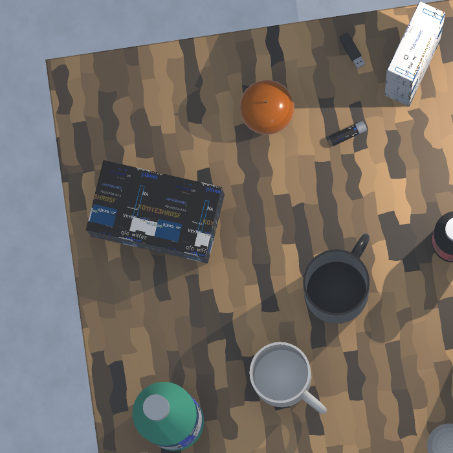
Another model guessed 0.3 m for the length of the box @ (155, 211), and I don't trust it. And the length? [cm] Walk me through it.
Distance ≈ 294.6 cm
Endpoints: (94, 197), (216, 225)
Size in the image = √((216 - 94)² + (225 - 197)²) = 125 px
Focal length ≈ 2290 px
Real size = distance · size in the image / focal length = 294.6 · 125 / 2290 = 16.1 cm
